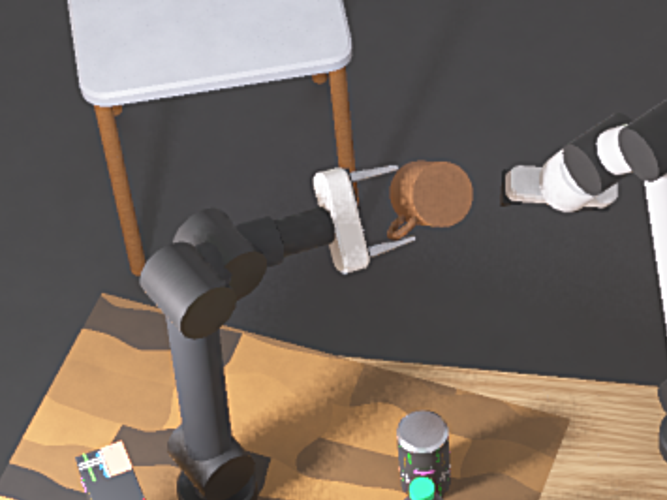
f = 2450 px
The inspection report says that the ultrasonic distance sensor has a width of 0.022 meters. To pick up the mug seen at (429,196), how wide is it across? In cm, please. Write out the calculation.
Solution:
Depth: about 301.4 cm
Endpoints: (391, 201), (470, 201)
Size in the image = 470 - 391 = 79 px
Real size = depth * size in the image / focal length = 301.4 * 79 / 2450 = 9.7 cm
